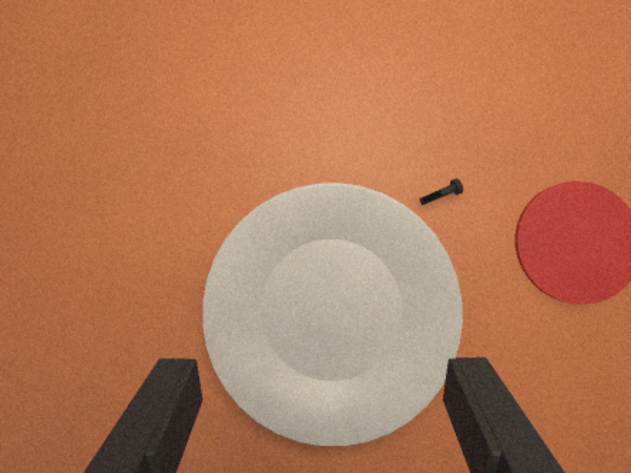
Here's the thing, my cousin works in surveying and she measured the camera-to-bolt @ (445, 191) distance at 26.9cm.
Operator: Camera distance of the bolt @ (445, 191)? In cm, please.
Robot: 26.9cm
